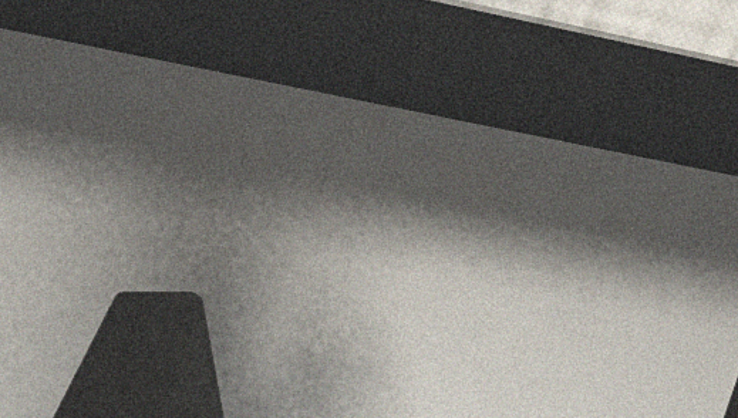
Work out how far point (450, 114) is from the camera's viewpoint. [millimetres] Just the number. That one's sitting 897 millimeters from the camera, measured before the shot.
897

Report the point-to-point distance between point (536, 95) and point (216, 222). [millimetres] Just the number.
434

